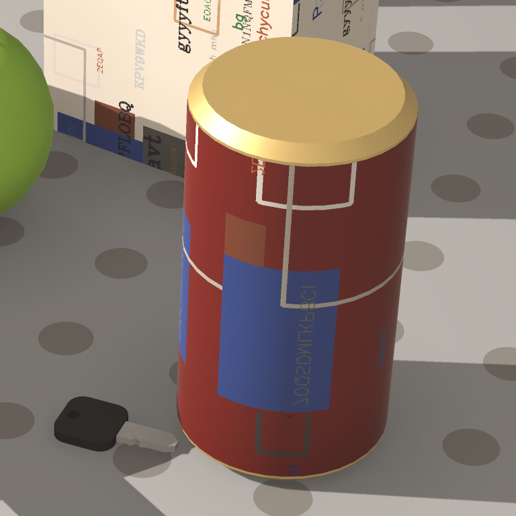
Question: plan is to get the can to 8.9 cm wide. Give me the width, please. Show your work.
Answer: Depth ≈ 71.3 cm
Edge pixels: (181, 254), (402, 262)
Apparent size = √((402 − 181)² + (262 − 254)²) = 221 px
Focal length ≈ 2430 px
Real size = depth × apparent size ÷ focal length = 71.3 × 221 ÷ 2430 = 6.5 cm
